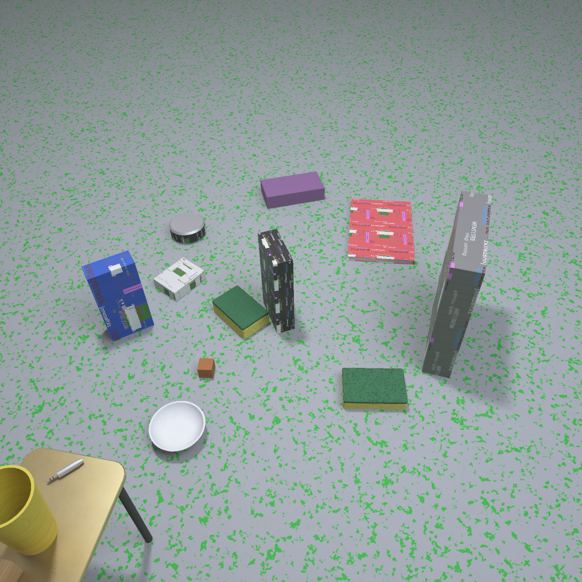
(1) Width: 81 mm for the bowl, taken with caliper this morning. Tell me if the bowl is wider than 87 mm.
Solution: no
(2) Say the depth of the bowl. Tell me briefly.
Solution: The bowl sits 806 mm from the camera.
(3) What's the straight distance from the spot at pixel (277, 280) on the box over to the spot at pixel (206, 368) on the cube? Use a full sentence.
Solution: Measured in 3D, the distance from the spot at pixel (277, 280) on the box to the spot at pixel (206, 368) on the cube is 182 mm.
